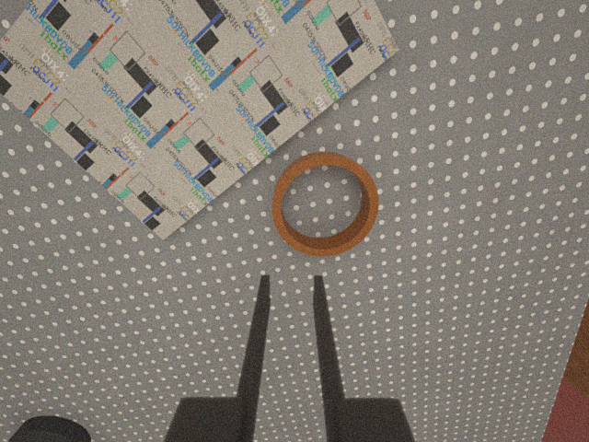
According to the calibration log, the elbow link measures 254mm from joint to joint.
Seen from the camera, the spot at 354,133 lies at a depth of 211mm.
